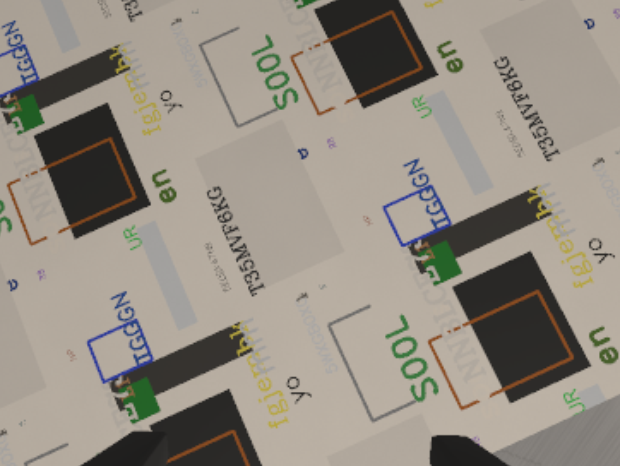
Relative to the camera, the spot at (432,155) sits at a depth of 16 centimetres.
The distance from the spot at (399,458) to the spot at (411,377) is 2.4 centimetres.
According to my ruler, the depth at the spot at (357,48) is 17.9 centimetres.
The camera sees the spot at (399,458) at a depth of 15.1 centimetres.
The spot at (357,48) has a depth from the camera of 17.9 centimetres.
